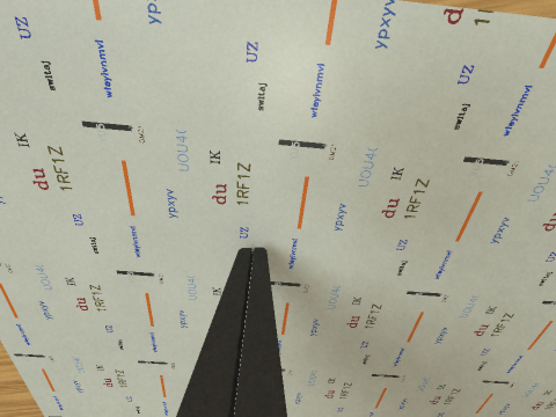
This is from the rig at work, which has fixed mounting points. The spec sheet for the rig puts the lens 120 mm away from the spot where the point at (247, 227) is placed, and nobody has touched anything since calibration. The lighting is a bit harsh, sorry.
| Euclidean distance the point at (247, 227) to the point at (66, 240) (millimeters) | 74 |
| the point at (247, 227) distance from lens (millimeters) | 120 |
